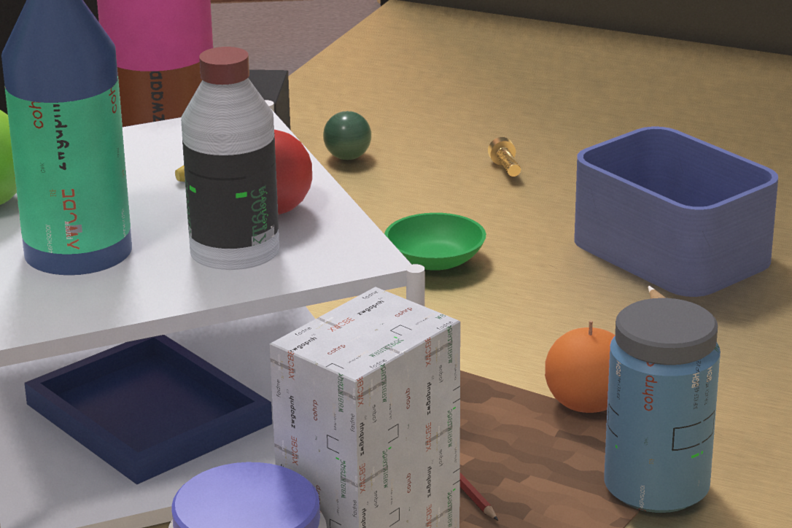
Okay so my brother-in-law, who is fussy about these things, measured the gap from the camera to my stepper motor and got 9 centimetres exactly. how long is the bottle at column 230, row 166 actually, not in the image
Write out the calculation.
Depth ≈ 123.5 cm
Endpoints: (222, 46), (236, 269)
Apparent size = √((236 - 222)² + (269 - 46)²) = 223 px
Focal length ≈ 1990 px
Physical size = depth × apparent size / focal length = 123.5 × 223 / 1990 = 13.8 cm
